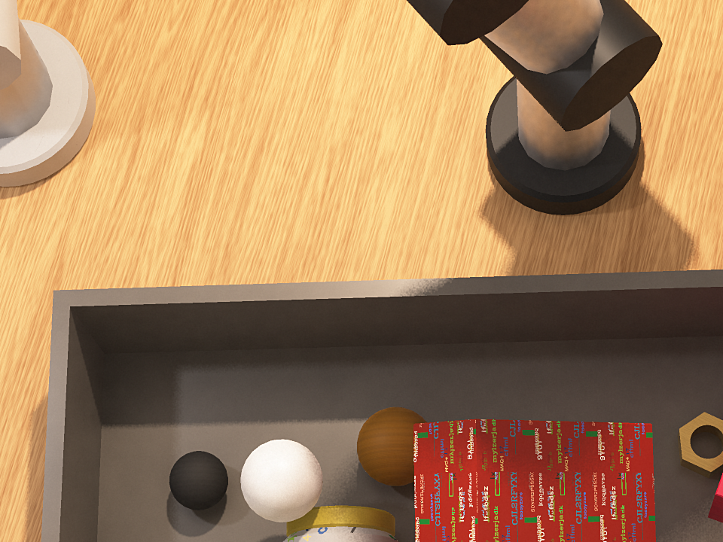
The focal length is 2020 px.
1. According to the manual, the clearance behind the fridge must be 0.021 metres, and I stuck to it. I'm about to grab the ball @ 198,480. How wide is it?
roughly 0.04 metres
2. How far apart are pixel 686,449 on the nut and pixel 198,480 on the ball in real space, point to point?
roughly 0.35 metres
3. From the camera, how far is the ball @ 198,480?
roughly 1.45 metres
